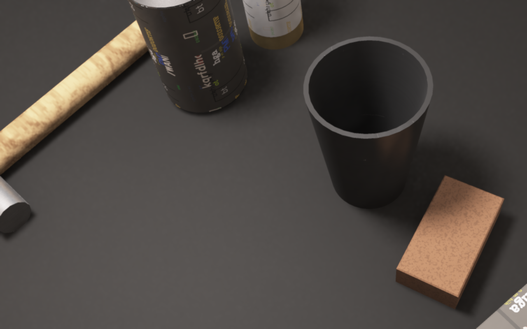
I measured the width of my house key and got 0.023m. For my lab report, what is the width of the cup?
Around 0.07m
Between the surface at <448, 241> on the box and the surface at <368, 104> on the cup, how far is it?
Around 0.1m
